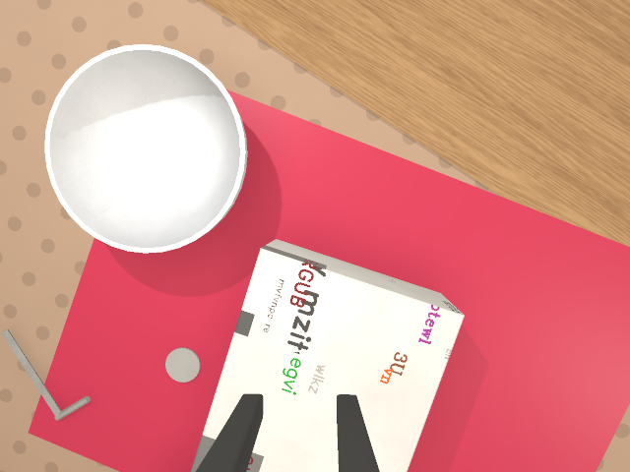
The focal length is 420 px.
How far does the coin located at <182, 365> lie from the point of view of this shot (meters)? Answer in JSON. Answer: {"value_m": 0.304}
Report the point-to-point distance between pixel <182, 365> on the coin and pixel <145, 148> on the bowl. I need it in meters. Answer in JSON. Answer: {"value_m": 0.155}
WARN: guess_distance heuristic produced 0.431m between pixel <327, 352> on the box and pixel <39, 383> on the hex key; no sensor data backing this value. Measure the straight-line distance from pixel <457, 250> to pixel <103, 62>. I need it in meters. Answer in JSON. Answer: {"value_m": 0.249}
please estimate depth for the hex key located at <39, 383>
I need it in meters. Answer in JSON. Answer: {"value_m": 0.311}
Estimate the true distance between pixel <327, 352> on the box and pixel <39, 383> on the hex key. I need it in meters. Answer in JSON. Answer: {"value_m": 0.226}
